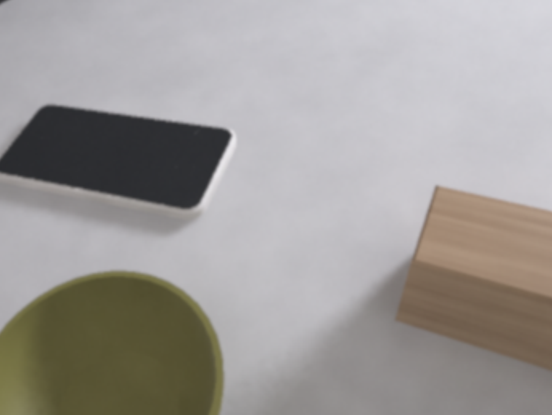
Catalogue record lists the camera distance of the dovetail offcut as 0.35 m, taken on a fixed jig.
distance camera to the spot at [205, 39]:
0.411 m
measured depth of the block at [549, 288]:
0.202 m
